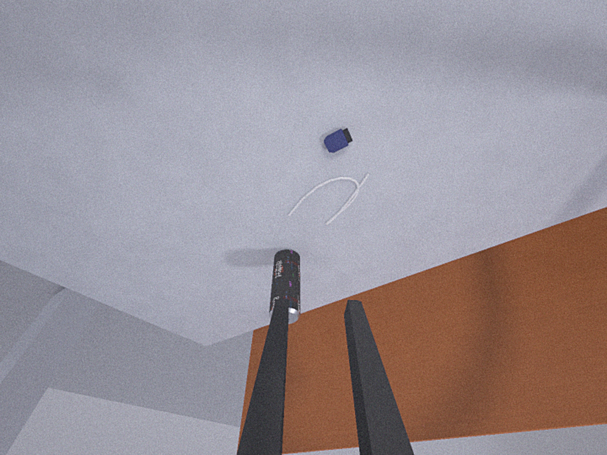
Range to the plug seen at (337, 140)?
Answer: Roughly 343 mm.
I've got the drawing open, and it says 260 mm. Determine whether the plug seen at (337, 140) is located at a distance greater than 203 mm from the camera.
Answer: Yes.
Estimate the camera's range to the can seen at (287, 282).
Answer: Roughly 340 mm.
